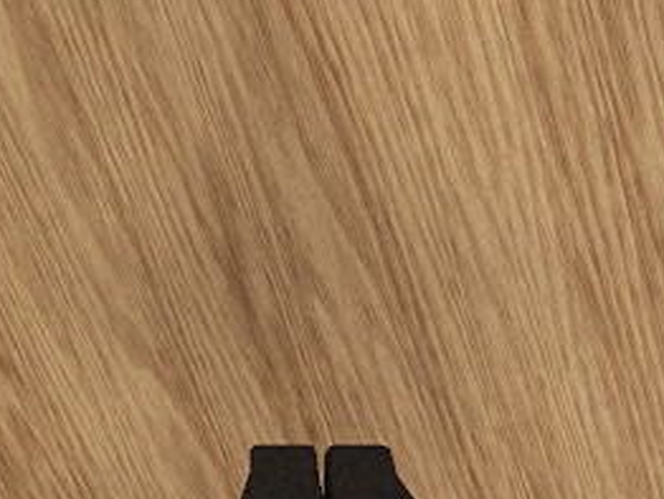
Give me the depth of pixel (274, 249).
About 267 mm.
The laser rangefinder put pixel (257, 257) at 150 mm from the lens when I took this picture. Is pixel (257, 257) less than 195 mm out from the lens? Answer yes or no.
Yes.
